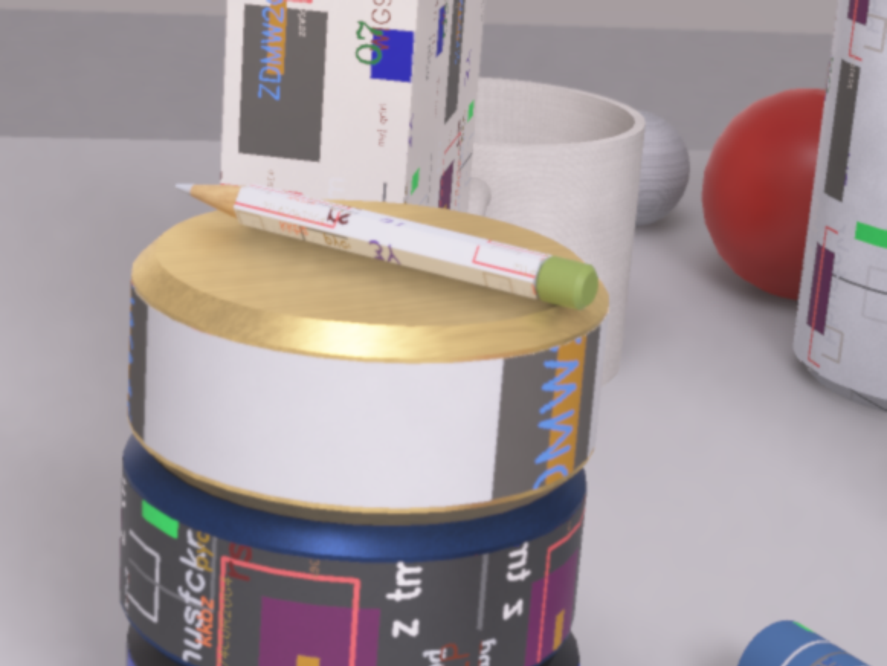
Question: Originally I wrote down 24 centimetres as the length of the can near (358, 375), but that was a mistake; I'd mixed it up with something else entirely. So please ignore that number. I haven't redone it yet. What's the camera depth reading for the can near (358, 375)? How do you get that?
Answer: True span ≈ 8.2 cm
Edge pixels: (130, 341), (596, 424)
Apparent span = √((596 - 130)² + (424 - 341)²) = 473 px
Focal length ≈ 2210 px
Distance = focal length × true span / apparent span = 2210 × 8.2 / 473 = 38.3 cm
